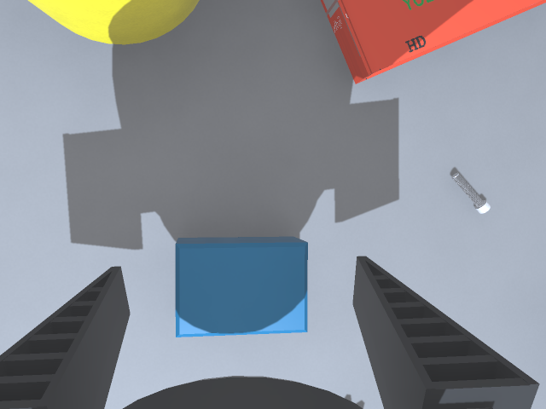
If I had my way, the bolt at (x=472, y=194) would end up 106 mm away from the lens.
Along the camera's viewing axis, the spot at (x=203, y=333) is 132 mm out.
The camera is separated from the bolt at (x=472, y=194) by 167 mm.
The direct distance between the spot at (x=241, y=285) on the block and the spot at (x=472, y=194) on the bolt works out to 94 mm.
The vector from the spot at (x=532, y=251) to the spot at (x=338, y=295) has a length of 79 mm.
